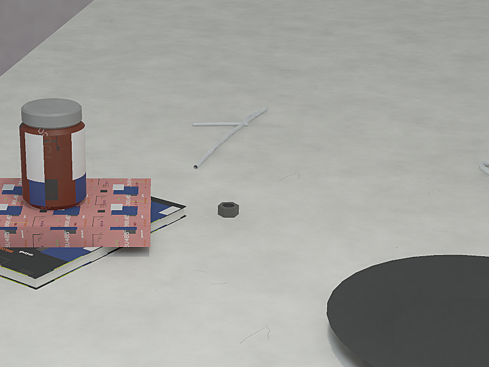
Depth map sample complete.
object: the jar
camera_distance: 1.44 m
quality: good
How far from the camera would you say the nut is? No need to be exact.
1.58 m from the camera.
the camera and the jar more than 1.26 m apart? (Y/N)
Y
